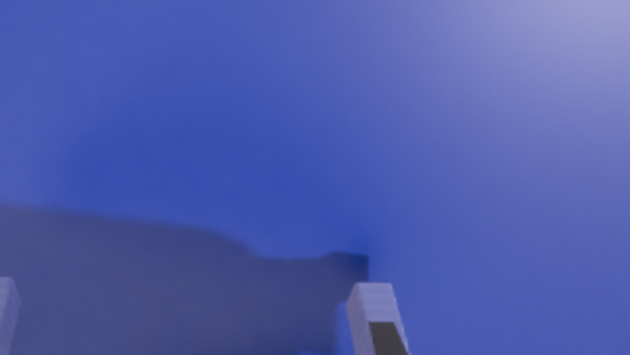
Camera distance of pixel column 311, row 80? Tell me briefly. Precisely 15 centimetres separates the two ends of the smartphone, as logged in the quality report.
Somewhere near 12.4 centimetres.
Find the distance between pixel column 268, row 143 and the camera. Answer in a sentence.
It's about 13.1 centimetres away.
